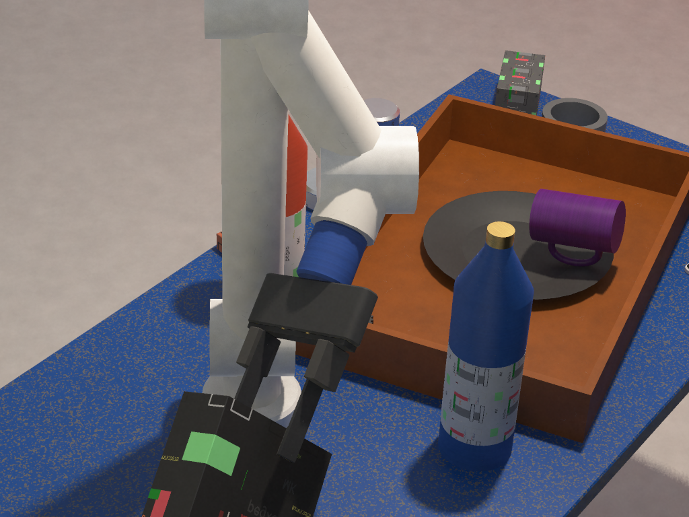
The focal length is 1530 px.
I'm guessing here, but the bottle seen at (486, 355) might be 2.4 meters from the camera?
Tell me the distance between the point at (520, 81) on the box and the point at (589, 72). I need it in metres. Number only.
2
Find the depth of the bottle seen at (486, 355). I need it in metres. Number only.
1.7
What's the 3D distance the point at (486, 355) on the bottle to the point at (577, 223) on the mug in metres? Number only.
0.4
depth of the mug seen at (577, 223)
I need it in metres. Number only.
2
